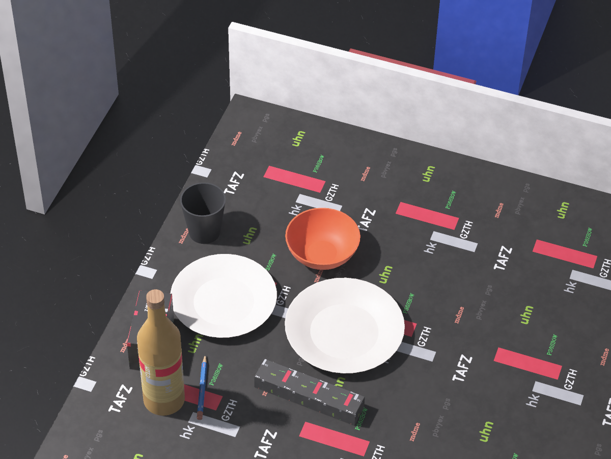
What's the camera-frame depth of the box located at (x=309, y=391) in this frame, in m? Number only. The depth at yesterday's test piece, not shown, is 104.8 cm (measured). 3.05
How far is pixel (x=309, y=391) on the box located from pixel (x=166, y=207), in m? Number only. 1.63
